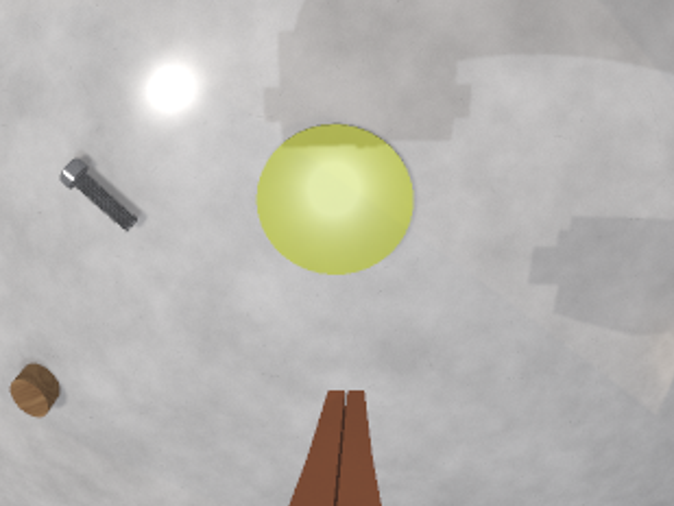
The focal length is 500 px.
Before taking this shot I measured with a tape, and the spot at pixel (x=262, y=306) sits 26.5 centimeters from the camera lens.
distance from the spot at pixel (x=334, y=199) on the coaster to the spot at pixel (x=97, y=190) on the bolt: 12 centimeters
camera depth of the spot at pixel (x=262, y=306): 26.5 centimeters
